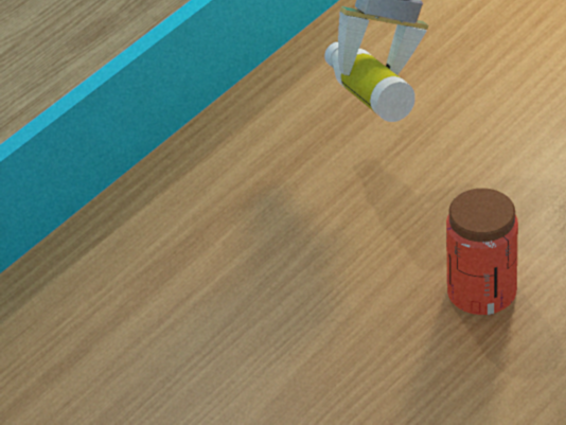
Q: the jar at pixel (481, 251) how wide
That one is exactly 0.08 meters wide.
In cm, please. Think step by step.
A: Real span = 8.0 cm, as given
No estimate is needed, so the answer is 8.0 cm.
